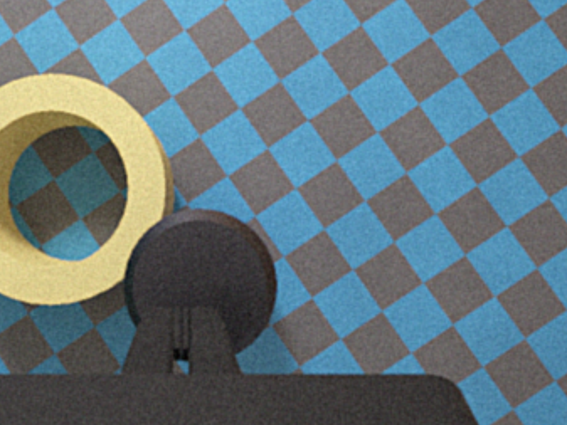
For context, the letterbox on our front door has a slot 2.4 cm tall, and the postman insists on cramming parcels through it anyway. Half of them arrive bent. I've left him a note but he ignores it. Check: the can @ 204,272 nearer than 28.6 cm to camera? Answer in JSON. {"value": true}
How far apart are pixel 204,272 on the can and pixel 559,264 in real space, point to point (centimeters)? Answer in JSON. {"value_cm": 22.7}
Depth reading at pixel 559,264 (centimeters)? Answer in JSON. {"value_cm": 36.1}
